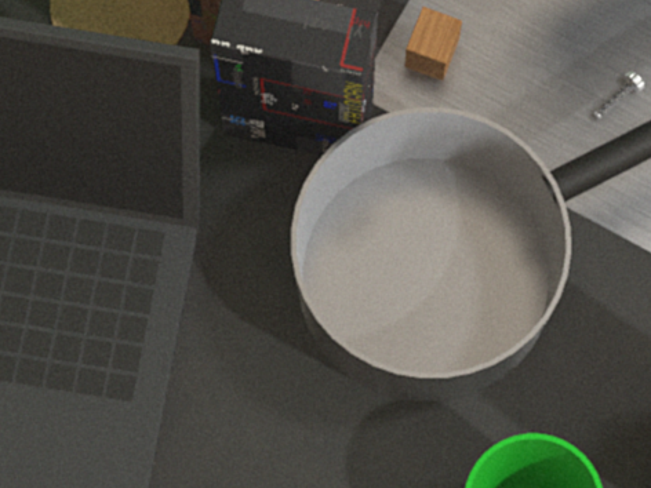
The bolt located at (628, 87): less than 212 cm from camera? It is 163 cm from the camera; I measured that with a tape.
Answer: Yes.
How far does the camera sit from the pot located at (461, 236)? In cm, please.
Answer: 161 cm.
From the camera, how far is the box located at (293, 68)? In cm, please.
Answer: 145 cm.
